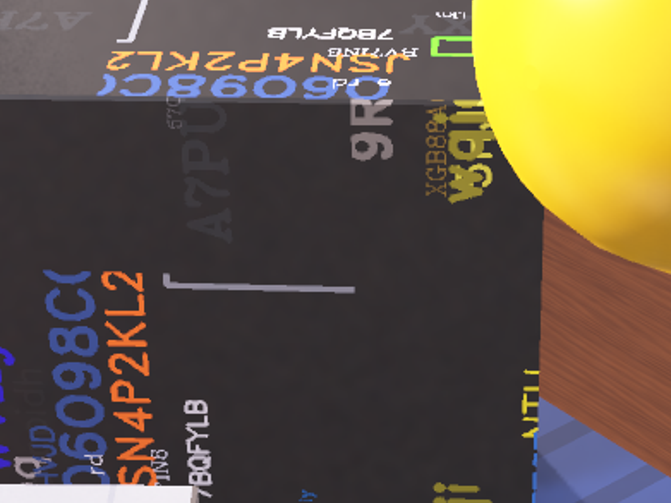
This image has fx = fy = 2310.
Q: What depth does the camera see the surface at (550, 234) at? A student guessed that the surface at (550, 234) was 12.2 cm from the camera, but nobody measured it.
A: 270.1 cm
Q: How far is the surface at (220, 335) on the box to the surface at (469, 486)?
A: 6.7 cm
